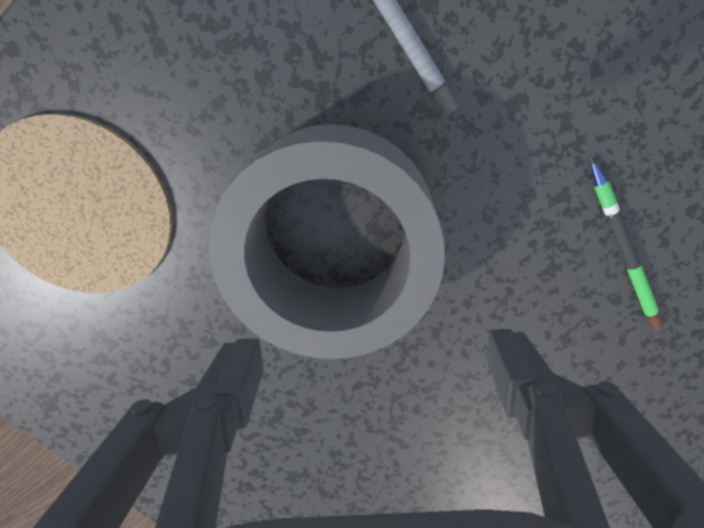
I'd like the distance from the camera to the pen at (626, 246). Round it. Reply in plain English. In camera coordinates, the pen at (626, 246) has a depth of 27 cm.
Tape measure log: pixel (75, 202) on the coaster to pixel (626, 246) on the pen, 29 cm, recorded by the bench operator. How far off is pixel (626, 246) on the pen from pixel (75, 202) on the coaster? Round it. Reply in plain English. The direct distance between pixel (75, 202) on the coaster and pixel (626, 246) on the pen works out to 29 cm.
